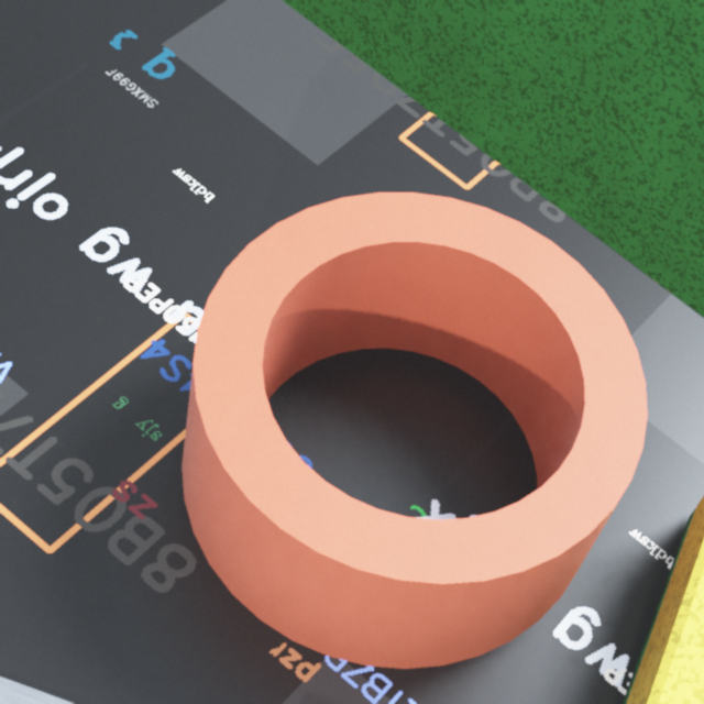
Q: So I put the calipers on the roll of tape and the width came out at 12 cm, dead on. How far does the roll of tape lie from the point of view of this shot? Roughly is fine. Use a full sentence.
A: The roll of tape is at a depth of 48 cm.
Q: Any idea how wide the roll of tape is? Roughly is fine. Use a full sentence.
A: Measured across, the roll of tape comes to 12 cm.
